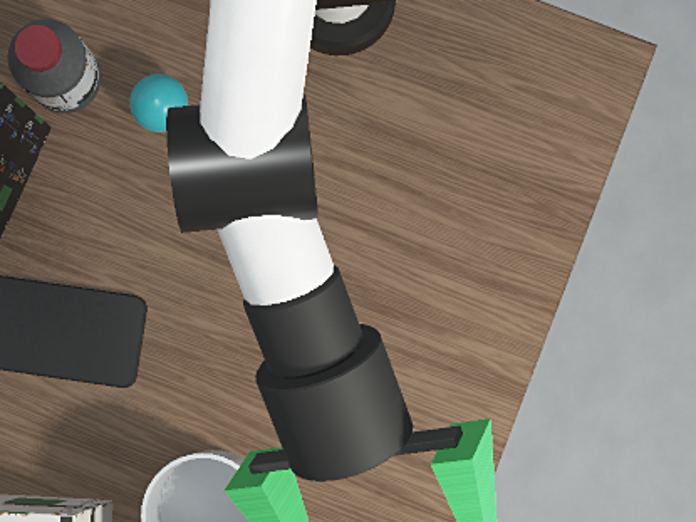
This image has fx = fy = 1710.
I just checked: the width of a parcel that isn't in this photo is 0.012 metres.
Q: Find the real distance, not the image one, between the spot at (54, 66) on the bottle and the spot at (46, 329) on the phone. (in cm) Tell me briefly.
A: roughly 20.1 cm
